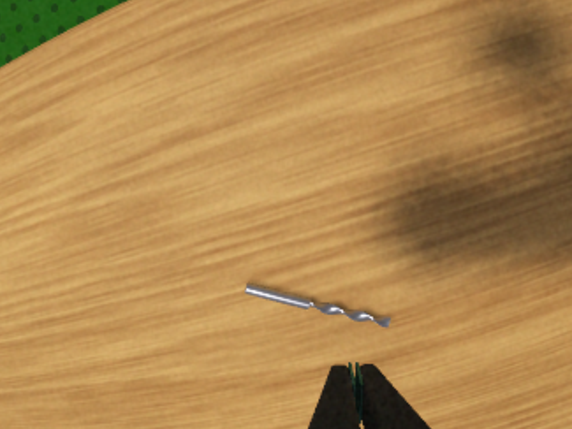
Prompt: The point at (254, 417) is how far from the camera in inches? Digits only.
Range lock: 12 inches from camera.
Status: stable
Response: 12

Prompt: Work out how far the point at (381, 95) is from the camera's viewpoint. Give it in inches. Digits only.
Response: 9

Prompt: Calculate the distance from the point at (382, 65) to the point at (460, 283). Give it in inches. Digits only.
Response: 5

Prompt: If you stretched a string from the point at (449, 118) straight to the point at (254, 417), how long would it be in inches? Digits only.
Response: 8

